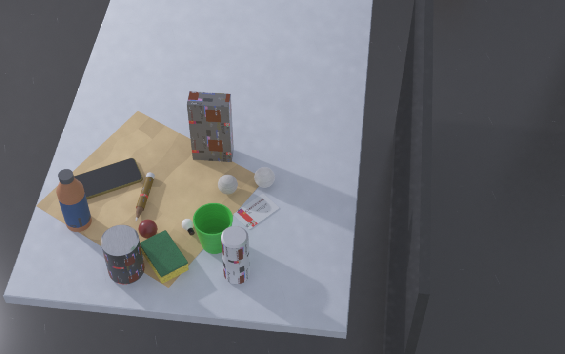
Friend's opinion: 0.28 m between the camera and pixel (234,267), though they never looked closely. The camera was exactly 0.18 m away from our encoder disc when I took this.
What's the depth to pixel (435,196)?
~2.76 m
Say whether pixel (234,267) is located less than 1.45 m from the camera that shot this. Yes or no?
no
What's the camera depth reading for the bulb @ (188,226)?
~1.86 m
